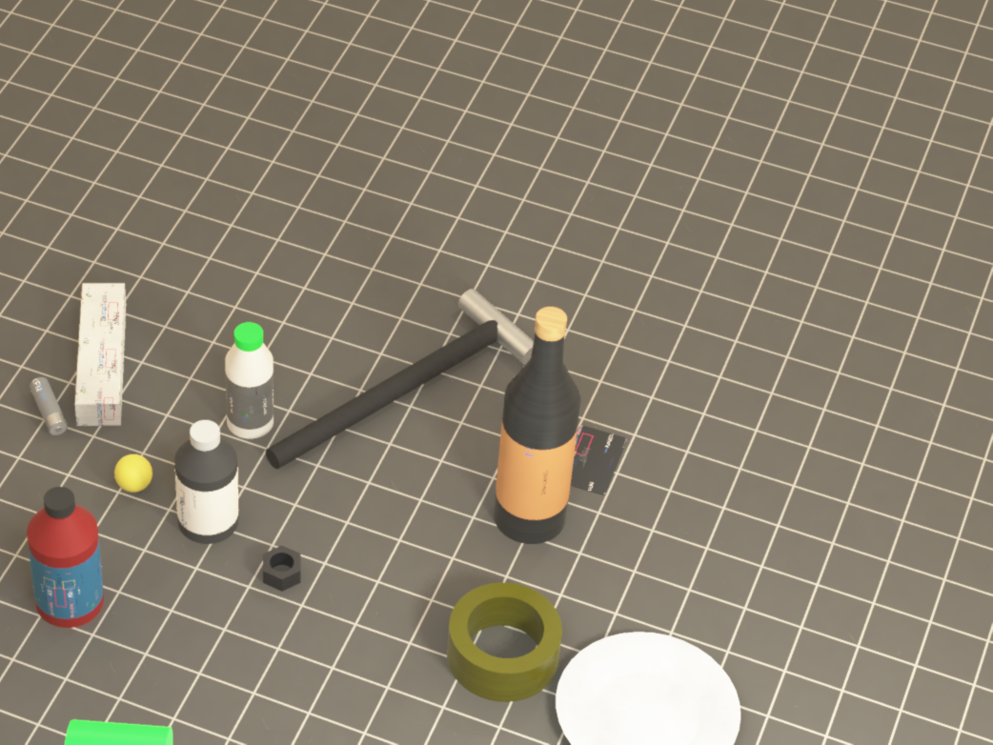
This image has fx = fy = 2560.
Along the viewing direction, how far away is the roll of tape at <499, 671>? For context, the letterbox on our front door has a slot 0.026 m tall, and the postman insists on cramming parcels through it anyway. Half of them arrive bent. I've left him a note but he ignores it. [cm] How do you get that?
Real size ≈ 11.0 cm
Opposite edges: (447, 637), (559, 647)
Apparent size = √((559 − 447)² + (647 − 637)²) = 112 px
Depth = focal length × real size ÷ apparent size = 2560 × 11.0 ÷ 112 = 251.4 cm
